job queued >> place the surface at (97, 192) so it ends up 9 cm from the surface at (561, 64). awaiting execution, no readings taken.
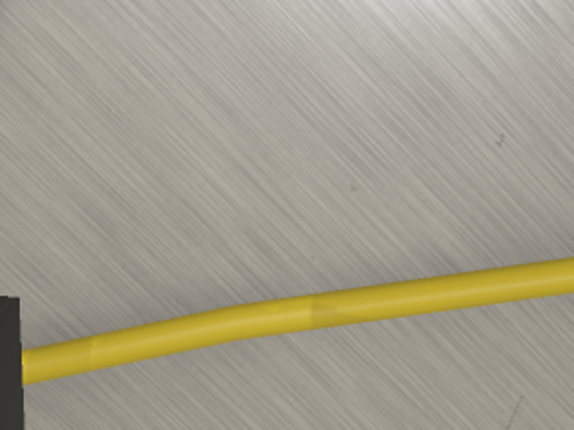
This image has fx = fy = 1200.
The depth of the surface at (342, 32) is 17 cm.
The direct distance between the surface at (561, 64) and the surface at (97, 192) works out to 7 cm.
